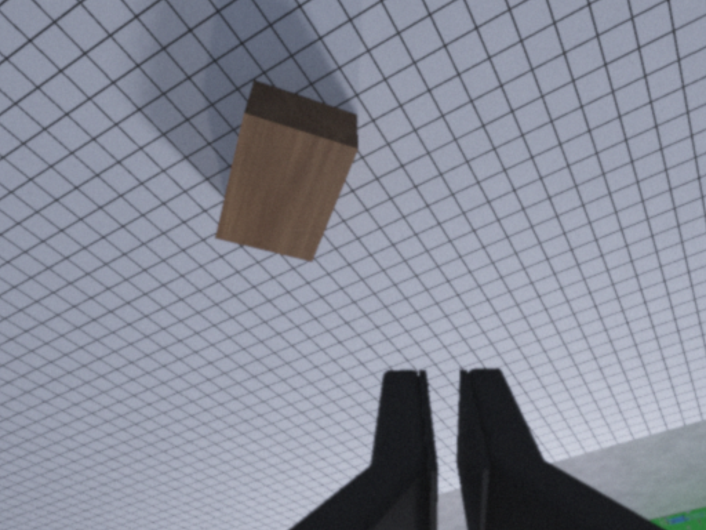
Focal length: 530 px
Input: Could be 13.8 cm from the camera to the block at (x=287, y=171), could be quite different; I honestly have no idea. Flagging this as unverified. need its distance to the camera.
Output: Roughly 28.5 cm
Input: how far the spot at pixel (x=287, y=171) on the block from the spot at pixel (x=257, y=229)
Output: Roughly 4.5 cm
